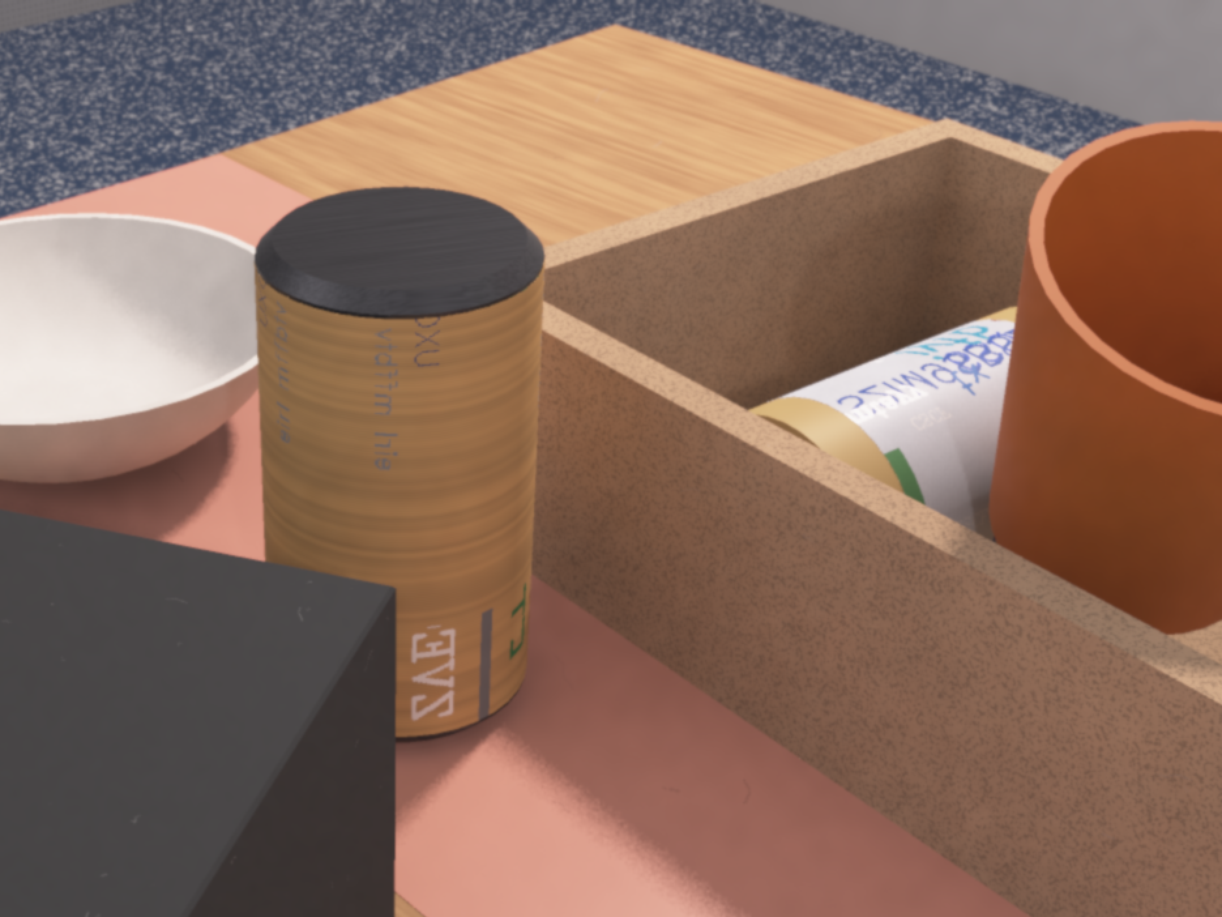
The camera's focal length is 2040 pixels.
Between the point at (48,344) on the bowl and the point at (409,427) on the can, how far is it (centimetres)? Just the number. 25.1
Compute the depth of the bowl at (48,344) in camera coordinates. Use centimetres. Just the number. 67.4
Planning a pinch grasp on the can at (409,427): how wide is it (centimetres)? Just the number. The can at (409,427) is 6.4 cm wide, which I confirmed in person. 6.4
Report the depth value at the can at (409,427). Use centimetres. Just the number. 45.1
